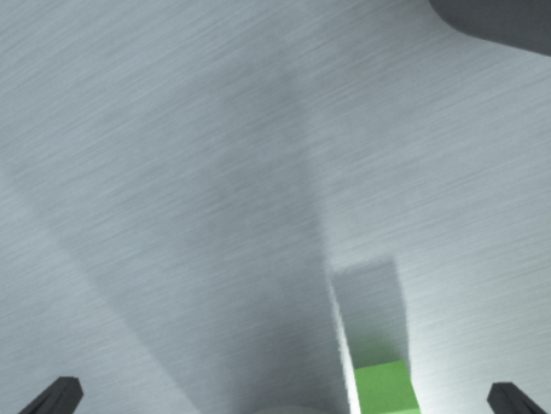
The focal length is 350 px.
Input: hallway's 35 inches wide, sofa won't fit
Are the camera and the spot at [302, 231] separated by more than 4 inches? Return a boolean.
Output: true
